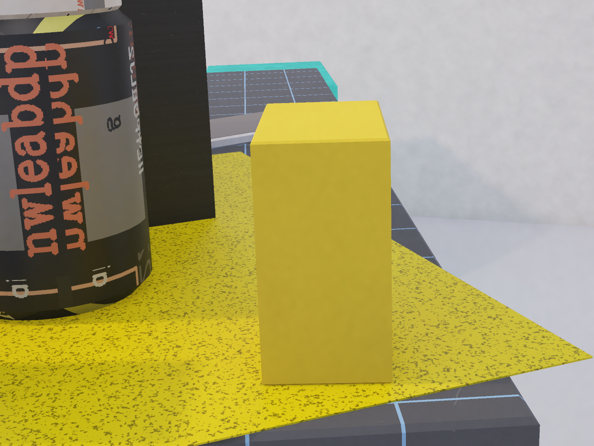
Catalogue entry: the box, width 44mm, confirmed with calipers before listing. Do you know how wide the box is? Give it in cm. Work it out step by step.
Actual size ≈ 4.4 cm, as given
No estimate is needed, so the answer is 4.4 cm.
